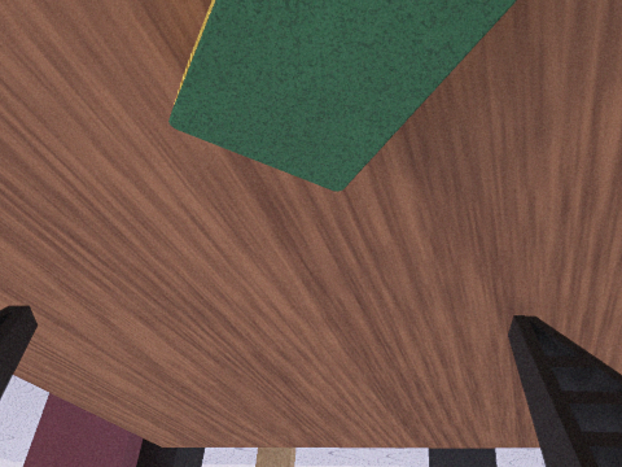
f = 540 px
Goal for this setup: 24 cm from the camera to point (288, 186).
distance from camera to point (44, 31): 19 cm
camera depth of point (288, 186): 24.9 cm
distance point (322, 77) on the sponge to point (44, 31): 10.5 cm
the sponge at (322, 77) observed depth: 15.9 cm
